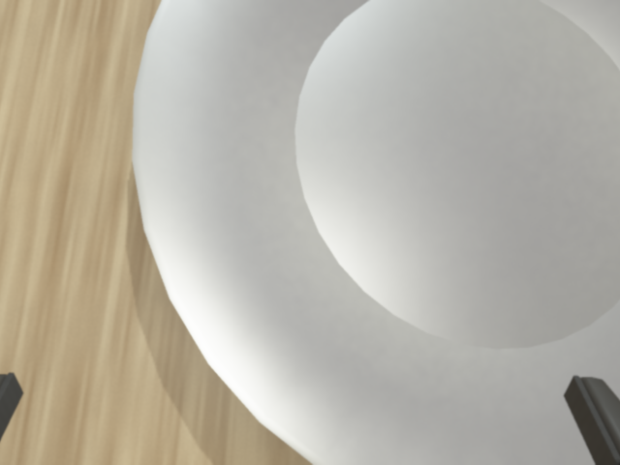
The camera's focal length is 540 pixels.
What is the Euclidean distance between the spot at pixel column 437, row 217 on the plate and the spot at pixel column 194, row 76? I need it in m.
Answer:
0.103 metres.
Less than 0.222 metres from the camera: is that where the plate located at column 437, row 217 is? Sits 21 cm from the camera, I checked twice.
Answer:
Yes.
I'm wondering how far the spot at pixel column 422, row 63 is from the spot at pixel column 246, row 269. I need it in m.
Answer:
0.116 metres.
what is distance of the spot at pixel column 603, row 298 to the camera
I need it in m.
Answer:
0.215 metres.
